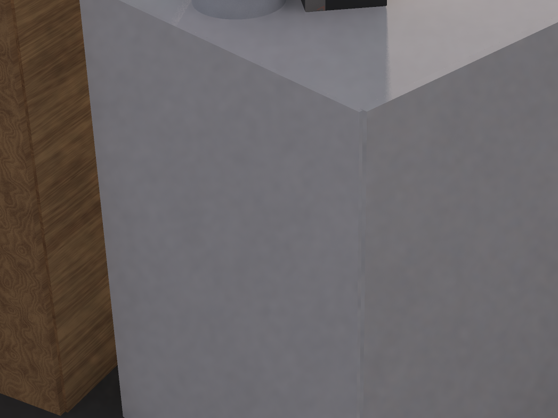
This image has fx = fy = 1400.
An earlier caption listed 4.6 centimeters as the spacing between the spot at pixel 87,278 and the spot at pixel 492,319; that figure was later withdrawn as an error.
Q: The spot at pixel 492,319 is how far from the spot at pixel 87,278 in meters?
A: 0.431 m
